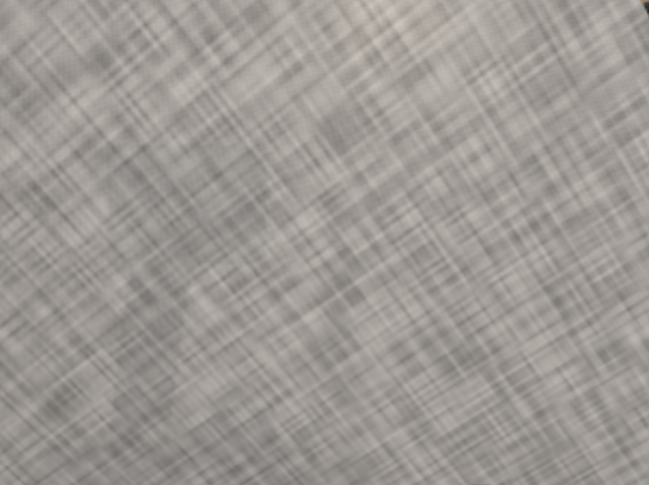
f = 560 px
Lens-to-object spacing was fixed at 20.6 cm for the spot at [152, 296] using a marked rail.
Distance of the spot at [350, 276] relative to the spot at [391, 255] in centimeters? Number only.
1.7

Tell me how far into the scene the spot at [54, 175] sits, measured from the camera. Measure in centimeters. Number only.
19.3

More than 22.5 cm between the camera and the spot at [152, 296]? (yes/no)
No.

